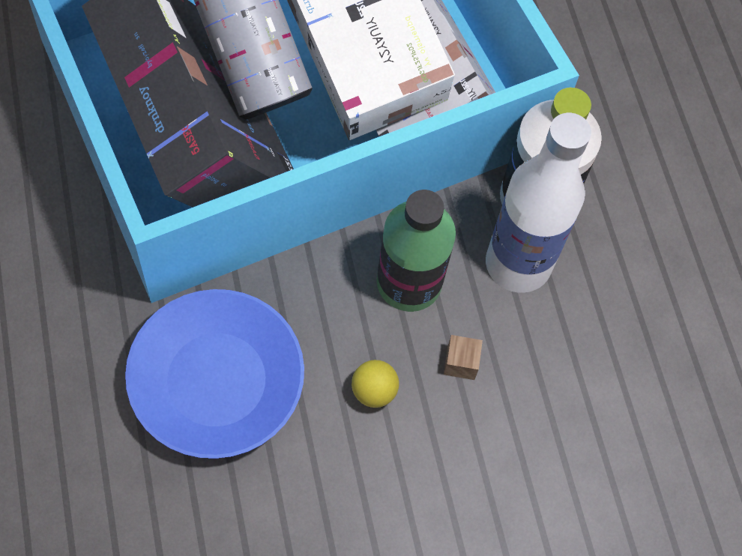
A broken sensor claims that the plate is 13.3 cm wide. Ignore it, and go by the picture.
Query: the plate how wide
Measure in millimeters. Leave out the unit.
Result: 148
